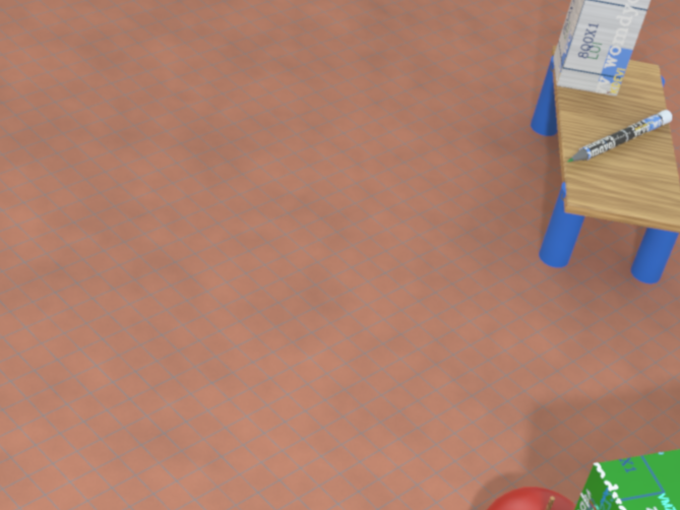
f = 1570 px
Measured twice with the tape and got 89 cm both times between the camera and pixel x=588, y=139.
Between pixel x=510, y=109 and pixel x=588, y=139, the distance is 11 cm.
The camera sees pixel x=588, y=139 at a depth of 89 cm.
